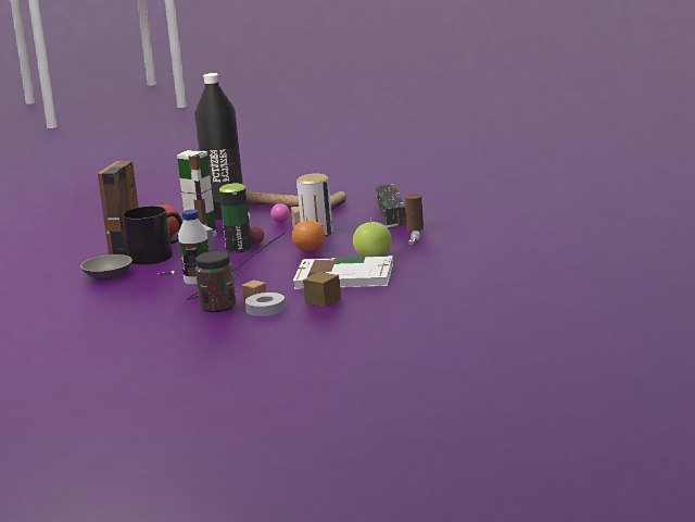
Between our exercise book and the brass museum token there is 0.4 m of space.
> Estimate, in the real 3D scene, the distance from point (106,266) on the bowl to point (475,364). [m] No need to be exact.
Roughly 0.9 m
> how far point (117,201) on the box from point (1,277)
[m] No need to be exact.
Roughly 0.3 m
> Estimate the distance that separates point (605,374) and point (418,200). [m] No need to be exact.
Roughly 0.9 m
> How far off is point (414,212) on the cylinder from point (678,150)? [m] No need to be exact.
Roughly 0.8 m
